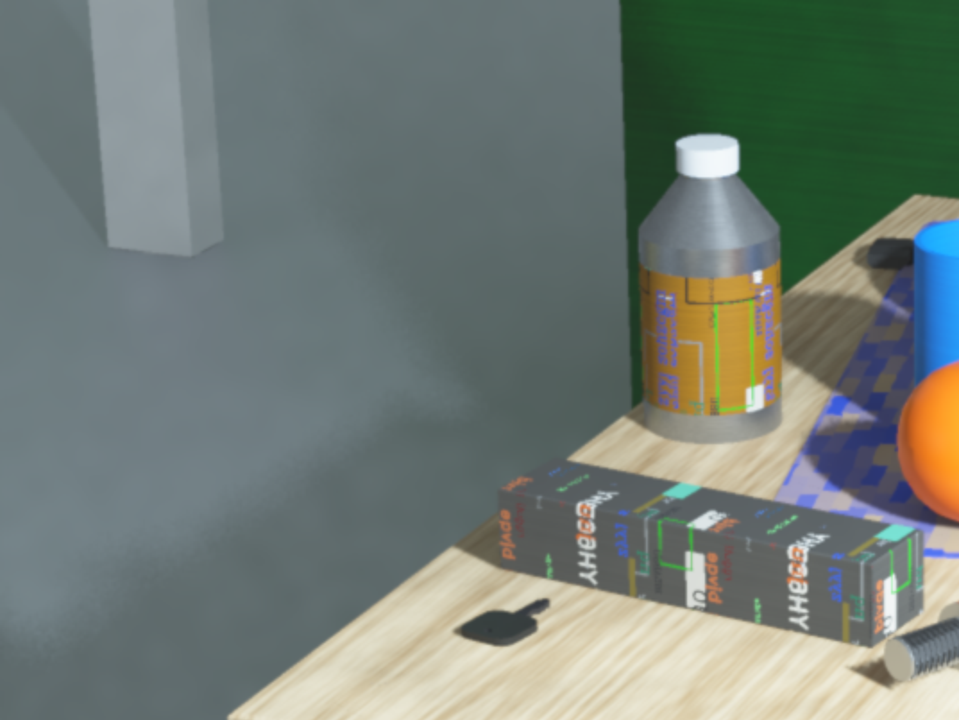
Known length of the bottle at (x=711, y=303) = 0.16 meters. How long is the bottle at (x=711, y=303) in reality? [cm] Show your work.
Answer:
Physical size = 16.0 cm (given)
No estimate is needed, so the answer is 16.0 cm.
